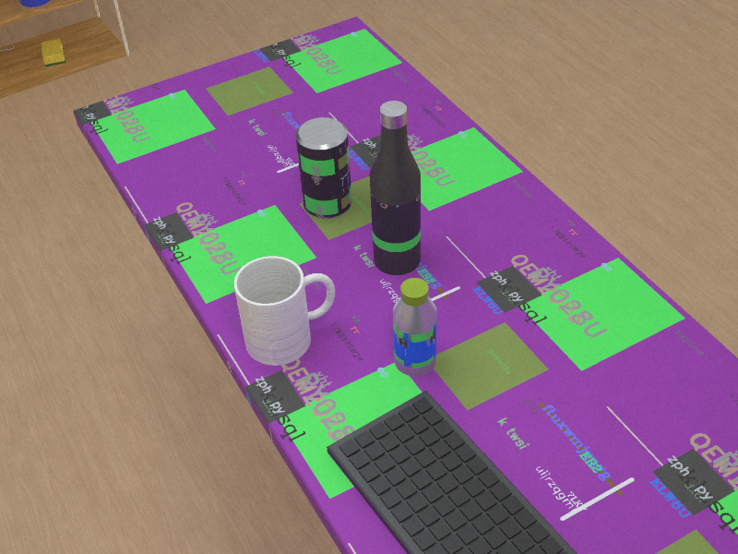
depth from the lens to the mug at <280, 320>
109.8 centimeters

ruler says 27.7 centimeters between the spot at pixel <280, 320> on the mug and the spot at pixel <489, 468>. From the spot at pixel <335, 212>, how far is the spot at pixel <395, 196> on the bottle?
18 centimeters

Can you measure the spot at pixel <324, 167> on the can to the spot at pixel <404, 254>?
15.4 centimeters

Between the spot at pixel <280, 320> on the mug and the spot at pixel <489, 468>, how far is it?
27.7 centimeters

